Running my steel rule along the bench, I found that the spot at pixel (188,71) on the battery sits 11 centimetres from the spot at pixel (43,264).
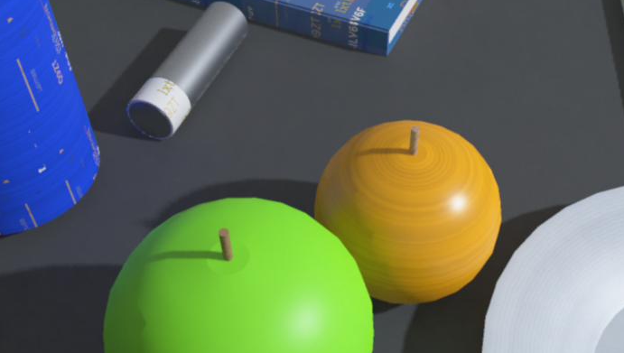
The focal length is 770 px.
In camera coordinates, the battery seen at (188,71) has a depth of 36.4 centimetres.
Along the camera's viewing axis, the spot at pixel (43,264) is 31.9 centimetres out.
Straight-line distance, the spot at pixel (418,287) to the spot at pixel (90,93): 20.8 centimetres.
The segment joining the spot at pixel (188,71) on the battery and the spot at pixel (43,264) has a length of 11 centimetres.
